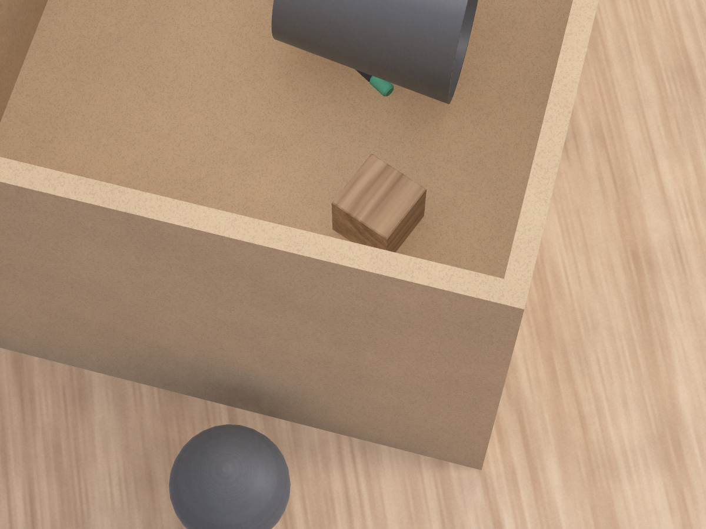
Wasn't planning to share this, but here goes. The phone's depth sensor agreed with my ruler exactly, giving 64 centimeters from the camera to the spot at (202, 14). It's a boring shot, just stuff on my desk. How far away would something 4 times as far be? 256 centimeters
